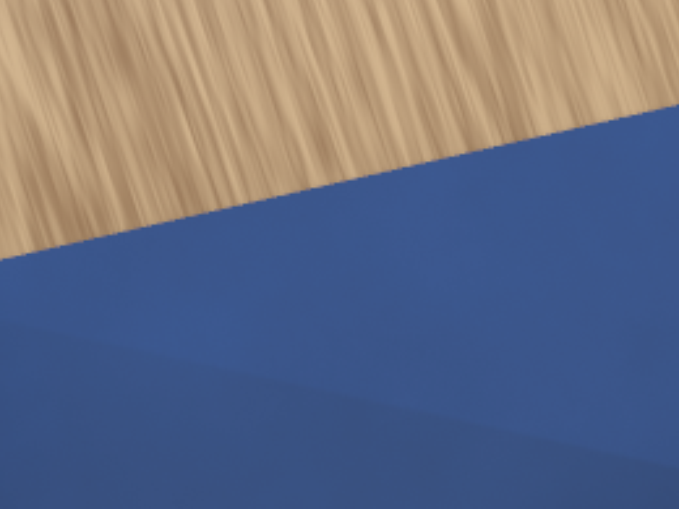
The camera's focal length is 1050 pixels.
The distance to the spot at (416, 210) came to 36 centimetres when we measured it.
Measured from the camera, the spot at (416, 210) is 36 centimetres away.
